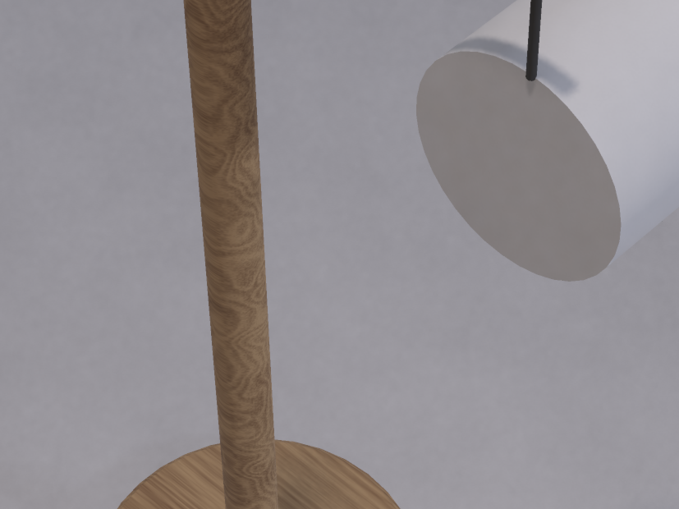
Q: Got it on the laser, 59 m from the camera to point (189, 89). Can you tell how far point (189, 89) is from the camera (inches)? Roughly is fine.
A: I think there's been a mix-up: it looks like 59 inches, not 59 m.
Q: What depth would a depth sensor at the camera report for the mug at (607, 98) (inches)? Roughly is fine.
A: 35 inches
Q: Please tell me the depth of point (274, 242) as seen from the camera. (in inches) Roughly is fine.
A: 57 inches
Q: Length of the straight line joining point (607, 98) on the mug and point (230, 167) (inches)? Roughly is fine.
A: 8 inches
